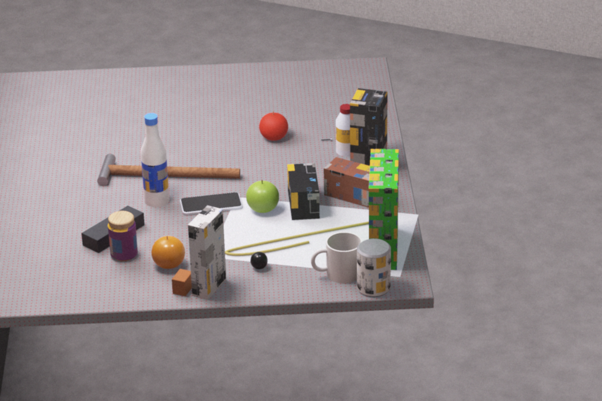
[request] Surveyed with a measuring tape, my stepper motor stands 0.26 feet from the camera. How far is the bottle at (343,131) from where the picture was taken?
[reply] 14.8 feet
